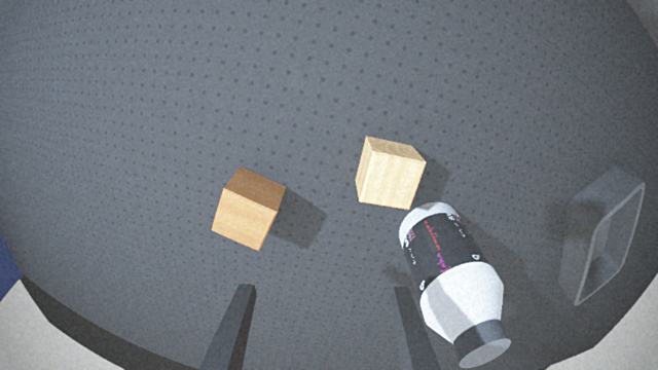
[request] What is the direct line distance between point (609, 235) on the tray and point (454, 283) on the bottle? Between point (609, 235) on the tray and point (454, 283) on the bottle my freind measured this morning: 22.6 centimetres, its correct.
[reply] 22.6 centimetres
